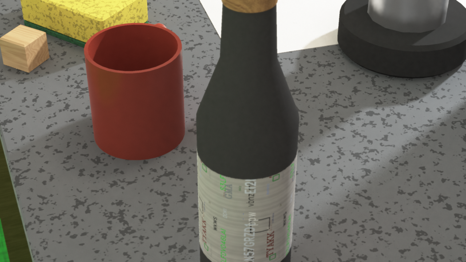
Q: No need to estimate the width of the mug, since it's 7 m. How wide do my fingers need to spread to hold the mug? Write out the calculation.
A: 7 m can't be right, so I'll go by the picture.
Depth ≈ 66.7 cm
Edge pixels: (88, 93), (183, 89)
Size in the image = √((183 − 88)² + (93 − 89)²) = 95 px
Focal length ≈ 850 px
True size = depth × size in the image / focal length = 66.7 × 95 / 850 = 7.5 cm
